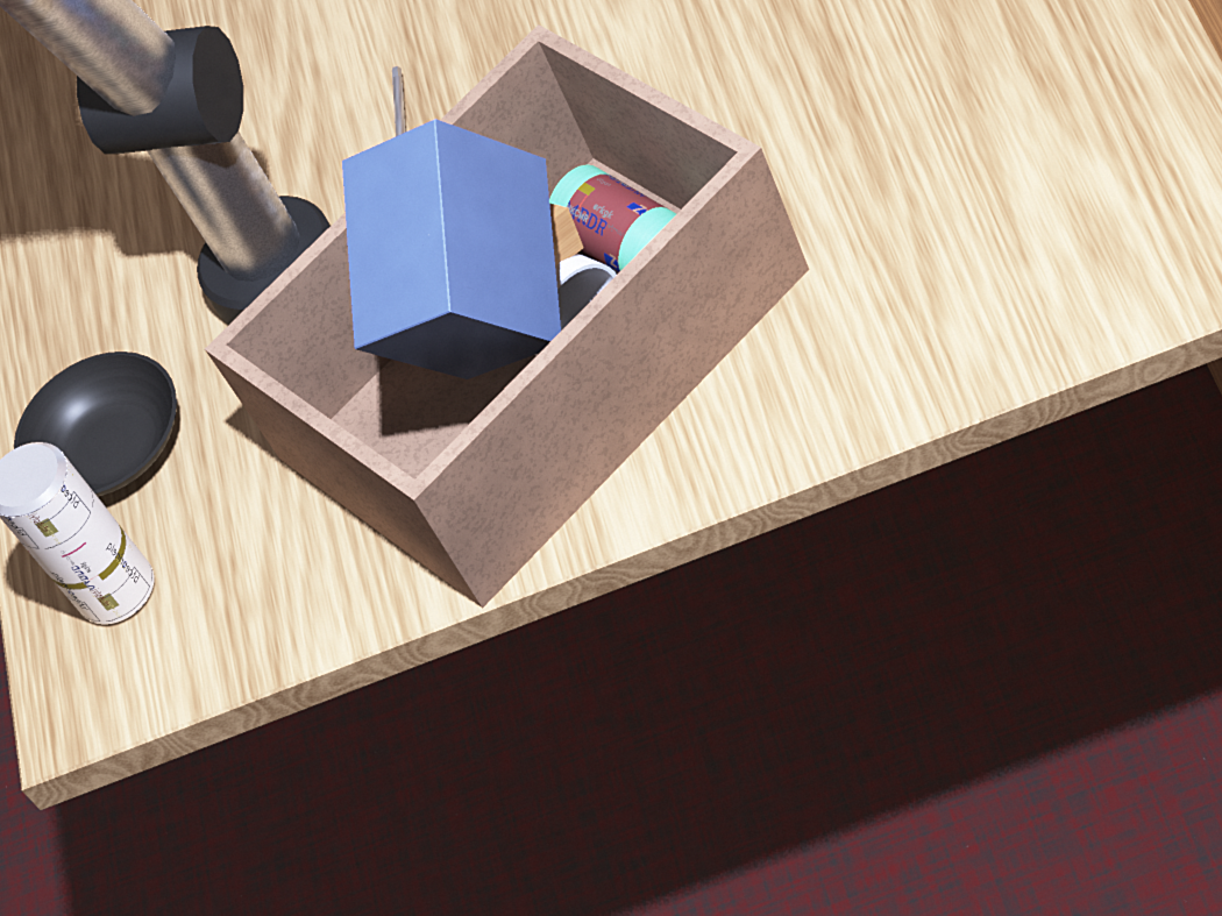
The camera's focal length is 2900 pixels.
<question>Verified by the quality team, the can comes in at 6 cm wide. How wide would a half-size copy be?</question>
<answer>3 cm</answer>
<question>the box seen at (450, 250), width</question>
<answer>approximately 14 cm</answer>
